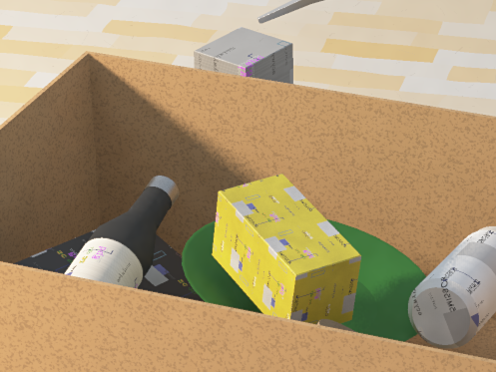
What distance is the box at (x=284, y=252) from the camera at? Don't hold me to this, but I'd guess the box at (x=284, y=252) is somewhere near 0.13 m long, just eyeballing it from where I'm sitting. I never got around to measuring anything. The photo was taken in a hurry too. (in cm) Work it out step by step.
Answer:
Physical size ≈ 15.5 cm
Endpoints: (222, 191), (347, 320)
Size in the image = √((347 − 222)² + (320 − 191)²) = 180 px
Focal length ≈ 2100 px
Depth = focal length × physical size / size in the image = 2100 × 15.5 / 180 = 180.8 cm
